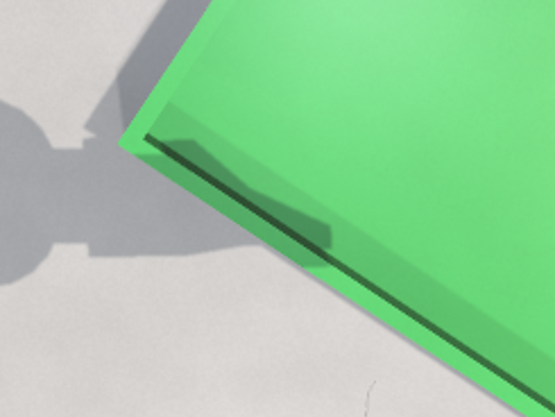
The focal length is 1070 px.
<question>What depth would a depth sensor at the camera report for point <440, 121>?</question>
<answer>approximately 22.5 cm</answer>
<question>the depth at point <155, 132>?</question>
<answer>approximately 22.4 cm</answer>
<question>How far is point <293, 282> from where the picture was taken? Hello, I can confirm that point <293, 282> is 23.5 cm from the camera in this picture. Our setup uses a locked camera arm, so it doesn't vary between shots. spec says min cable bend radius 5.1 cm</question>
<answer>23.5 cm</answer>
